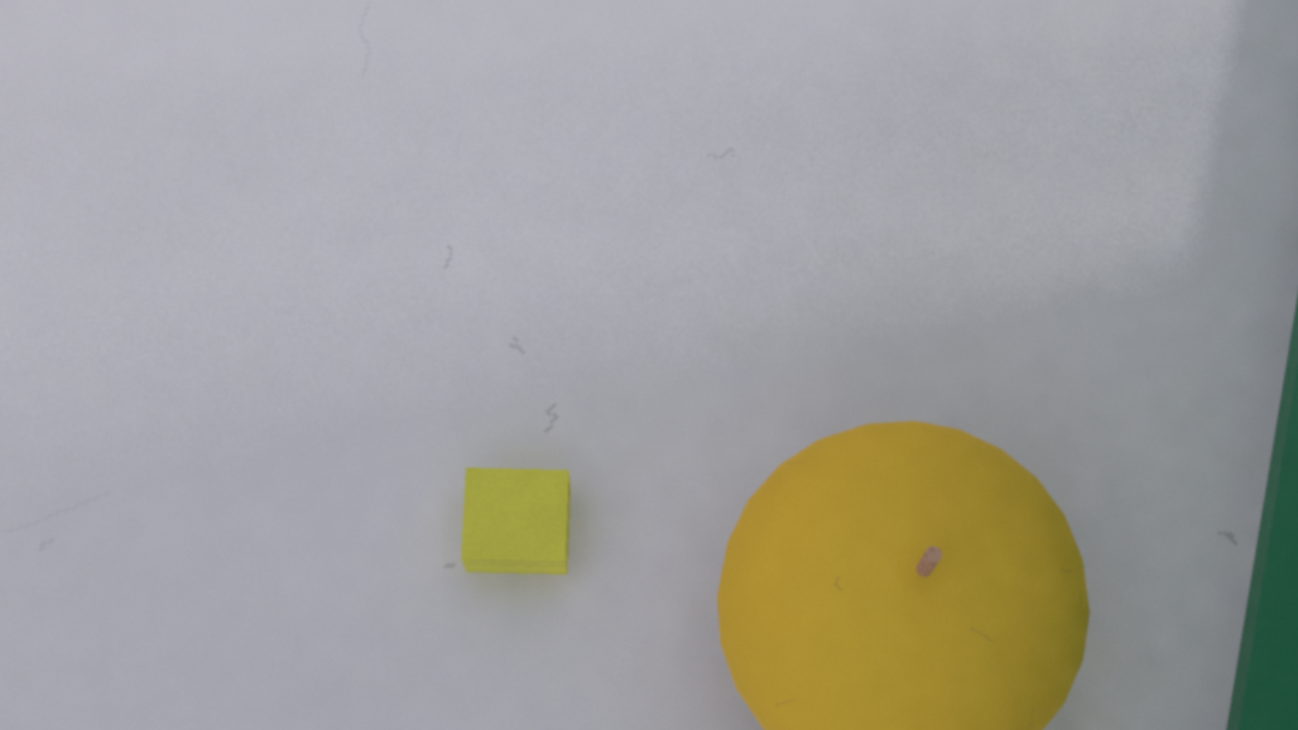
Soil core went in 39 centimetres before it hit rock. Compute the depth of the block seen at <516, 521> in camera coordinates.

35.5 centimetres

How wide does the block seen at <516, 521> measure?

1.9 centimetres

